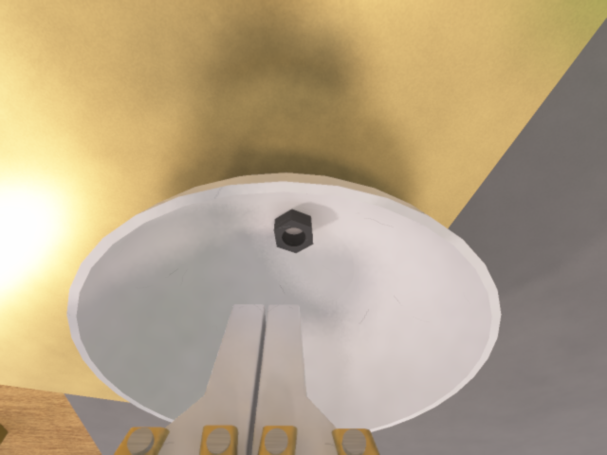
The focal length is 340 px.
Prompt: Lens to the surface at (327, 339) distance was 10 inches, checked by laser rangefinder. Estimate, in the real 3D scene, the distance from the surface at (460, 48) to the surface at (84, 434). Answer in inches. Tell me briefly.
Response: I get 152.5 inches.

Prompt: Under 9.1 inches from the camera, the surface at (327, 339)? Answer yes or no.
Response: No

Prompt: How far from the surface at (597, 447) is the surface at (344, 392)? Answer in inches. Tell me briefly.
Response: It comes to 16.5 inches.

